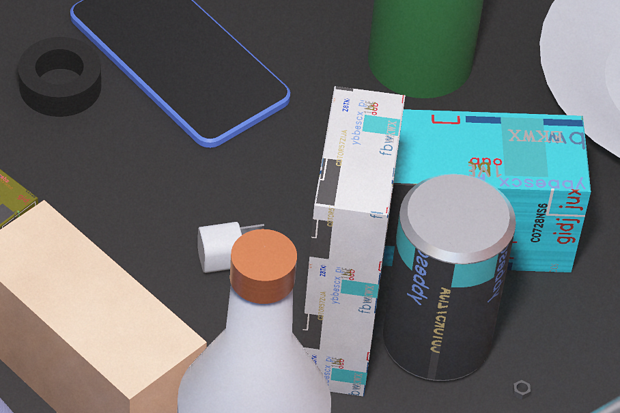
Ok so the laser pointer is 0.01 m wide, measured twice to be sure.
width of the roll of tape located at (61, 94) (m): 0.05
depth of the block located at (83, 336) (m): 1.23
